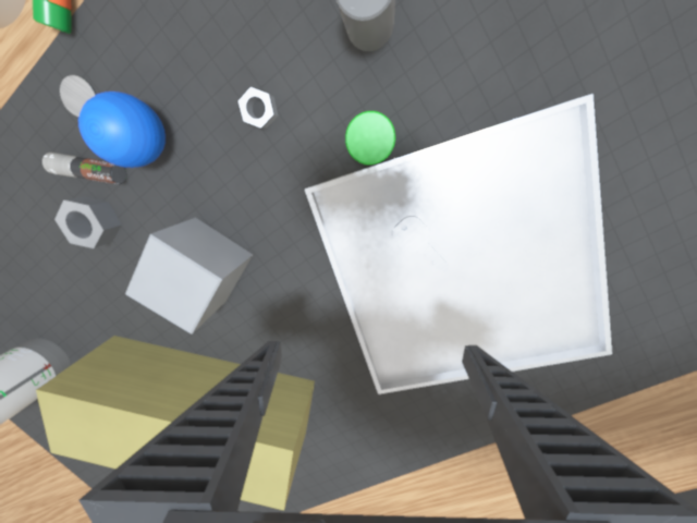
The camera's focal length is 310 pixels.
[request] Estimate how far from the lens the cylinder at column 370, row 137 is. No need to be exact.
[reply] 18 cm
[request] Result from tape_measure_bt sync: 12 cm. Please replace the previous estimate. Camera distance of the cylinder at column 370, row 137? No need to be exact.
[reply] 12 cm
